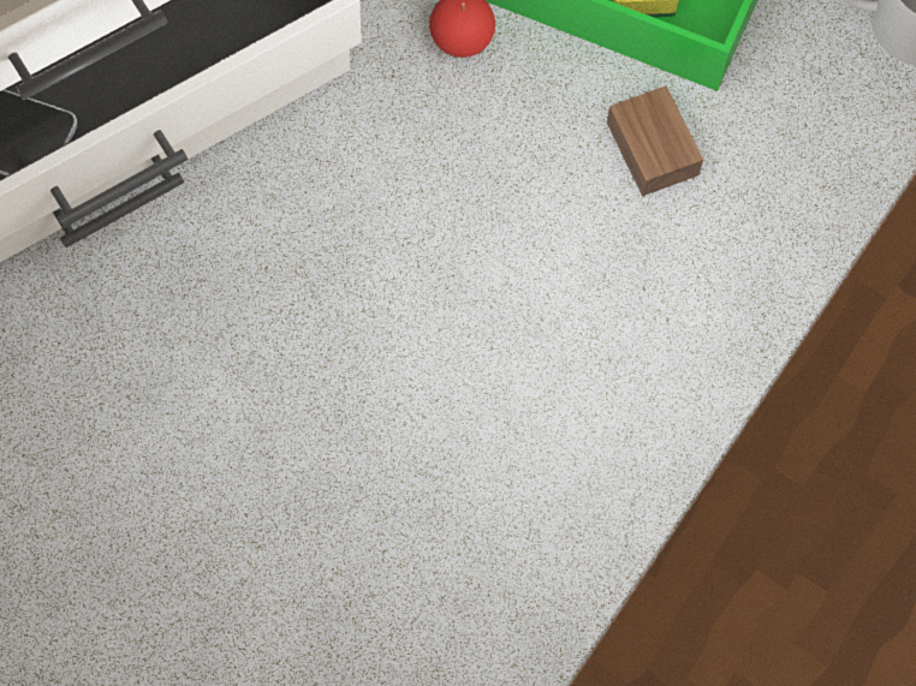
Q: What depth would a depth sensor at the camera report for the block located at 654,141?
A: approximately 200 centimeters
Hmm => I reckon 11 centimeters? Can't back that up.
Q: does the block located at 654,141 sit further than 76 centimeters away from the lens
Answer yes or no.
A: yes
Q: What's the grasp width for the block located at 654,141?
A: approximately 6 centimeters
